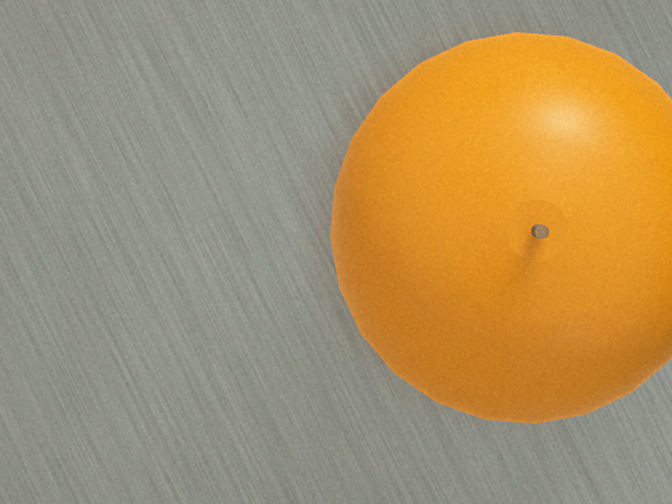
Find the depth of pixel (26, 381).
378 mm.

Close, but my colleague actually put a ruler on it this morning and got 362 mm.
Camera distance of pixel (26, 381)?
362 mm.

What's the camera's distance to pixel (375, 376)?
358 mm.

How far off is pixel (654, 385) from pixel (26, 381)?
136 mm.

